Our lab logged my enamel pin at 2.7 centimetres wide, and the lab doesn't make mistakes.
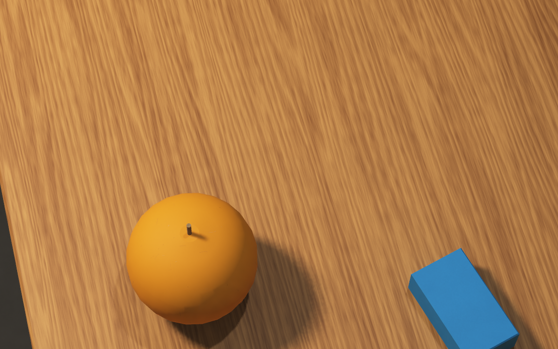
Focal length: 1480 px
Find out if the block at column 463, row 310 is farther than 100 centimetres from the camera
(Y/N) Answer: N
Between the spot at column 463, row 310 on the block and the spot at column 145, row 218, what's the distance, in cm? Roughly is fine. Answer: The segment joining the spot at column 463, row 310 on the block and the spot at column 145, row 218 has a length of 19 centimetres.
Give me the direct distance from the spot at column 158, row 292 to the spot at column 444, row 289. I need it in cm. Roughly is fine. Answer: The vector from the spot at column 158, row 292 to the spot at column 444, row 289 has a length of 17 centimetres.
